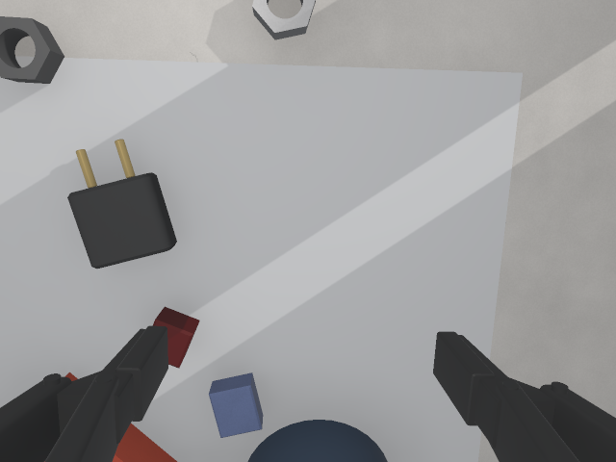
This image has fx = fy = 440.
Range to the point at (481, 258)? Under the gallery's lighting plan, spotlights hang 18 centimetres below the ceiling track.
Measured from the camera, the point at (481, 258) is 23.5 centimetres away.
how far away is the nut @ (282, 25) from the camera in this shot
The scene depth at the nut @ (282, 25) is 19.6 centimetres.
